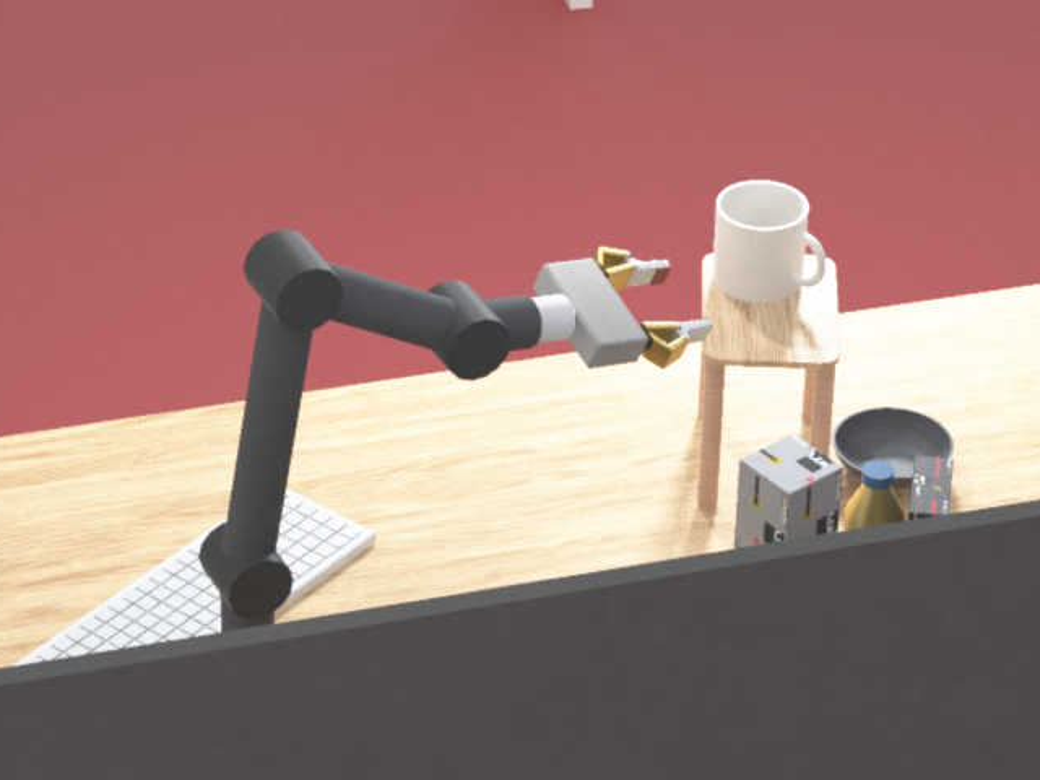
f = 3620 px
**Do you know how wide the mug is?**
0.1 m

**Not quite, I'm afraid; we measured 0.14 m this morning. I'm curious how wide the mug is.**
0.14 m

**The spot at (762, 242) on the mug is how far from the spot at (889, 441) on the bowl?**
0.41 m

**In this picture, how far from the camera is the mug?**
4.95 m

